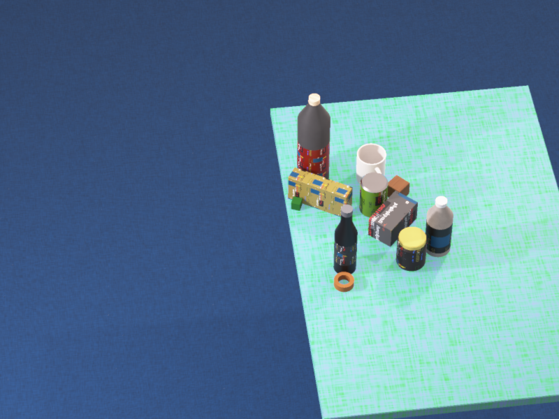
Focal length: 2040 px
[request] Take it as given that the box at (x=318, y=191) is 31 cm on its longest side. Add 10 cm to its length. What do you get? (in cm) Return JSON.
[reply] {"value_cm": 41}
